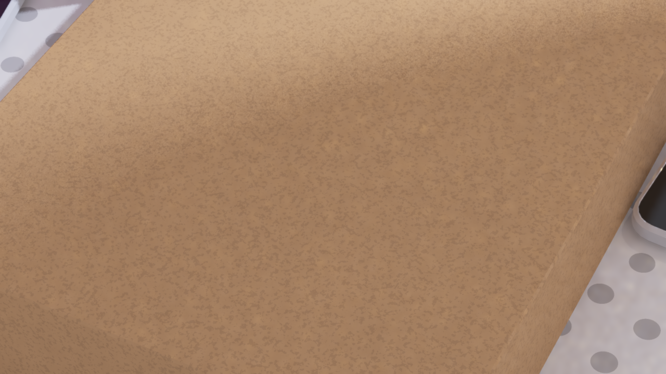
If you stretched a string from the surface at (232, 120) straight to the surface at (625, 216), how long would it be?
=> 16 cm
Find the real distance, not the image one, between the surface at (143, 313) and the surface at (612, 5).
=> 22.7 cm
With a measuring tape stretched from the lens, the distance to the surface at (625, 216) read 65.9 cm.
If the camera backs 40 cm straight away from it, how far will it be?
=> 105.9 cm
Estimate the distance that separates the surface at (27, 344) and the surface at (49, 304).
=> 2.6 cm
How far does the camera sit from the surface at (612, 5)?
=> 65.6 cm
